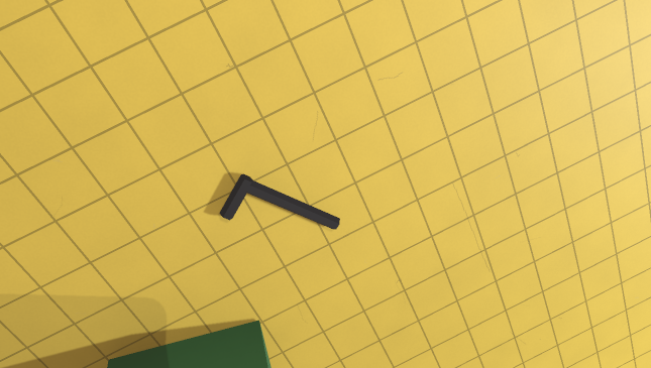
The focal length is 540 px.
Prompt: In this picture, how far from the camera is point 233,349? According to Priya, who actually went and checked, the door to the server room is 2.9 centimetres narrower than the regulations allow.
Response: It's about 21.6 centimetres away.

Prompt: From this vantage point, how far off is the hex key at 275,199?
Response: It's about 20.3 centimetres away.

